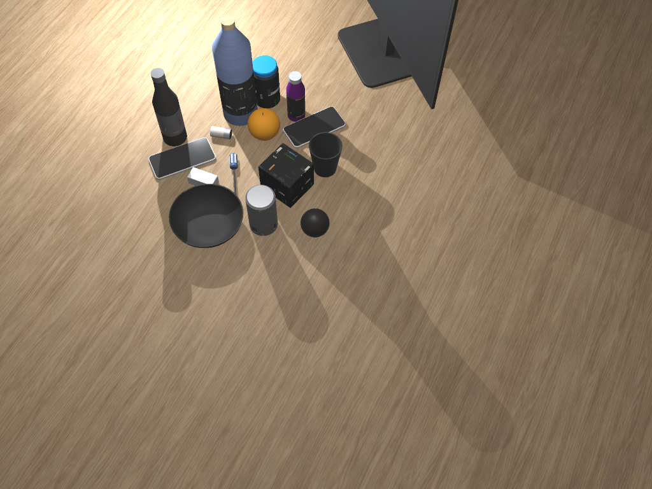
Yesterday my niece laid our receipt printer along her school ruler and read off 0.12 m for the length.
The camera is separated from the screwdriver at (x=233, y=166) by 1.75 m.
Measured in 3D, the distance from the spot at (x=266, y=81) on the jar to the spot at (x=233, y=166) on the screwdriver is 0.22 m.
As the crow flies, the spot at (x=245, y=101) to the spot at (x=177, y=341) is 0.6 m.
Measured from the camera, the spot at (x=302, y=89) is 1.75 m away.
